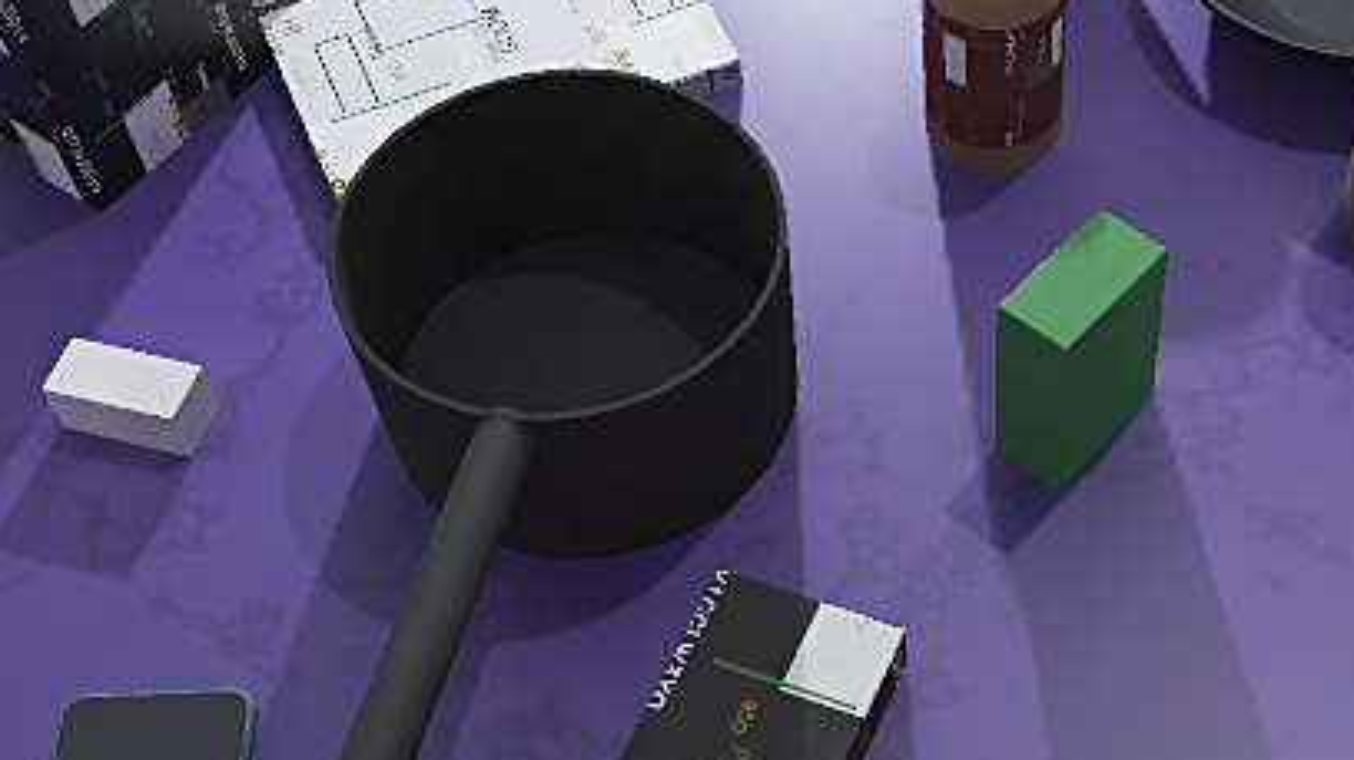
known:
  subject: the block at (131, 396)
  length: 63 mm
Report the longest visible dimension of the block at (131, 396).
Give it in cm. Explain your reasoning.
Real span ≈ 6.3 cm (as stated)
So the length is 6.3 cm.
